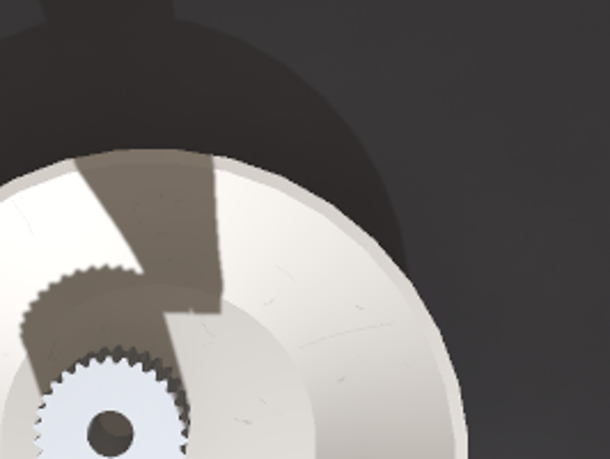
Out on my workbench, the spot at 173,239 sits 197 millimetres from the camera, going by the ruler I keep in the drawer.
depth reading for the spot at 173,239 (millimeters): 197
